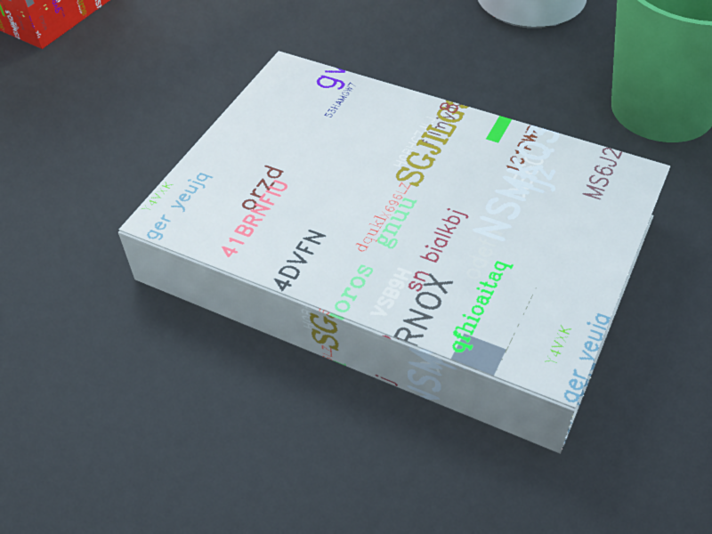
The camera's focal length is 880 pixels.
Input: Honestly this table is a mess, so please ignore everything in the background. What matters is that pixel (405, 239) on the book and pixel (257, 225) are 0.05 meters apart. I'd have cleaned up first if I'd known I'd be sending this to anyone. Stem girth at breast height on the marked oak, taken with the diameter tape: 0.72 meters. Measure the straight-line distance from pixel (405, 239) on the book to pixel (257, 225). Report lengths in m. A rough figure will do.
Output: 0.05
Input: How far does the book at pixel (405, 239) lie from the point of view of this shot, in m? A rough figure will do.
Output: 0.29
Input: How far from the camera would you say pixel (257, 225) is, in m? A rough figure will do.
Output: 0.3
